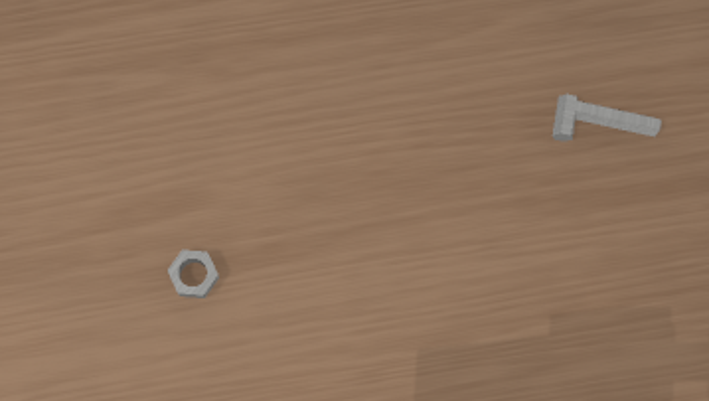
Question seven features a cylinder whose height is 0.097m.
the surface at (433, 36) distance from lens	0.368m
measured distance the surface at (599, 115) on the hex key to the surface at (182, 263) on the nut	0.203m
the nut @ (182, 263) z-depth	0.313m
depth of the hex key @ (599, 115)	0.359m
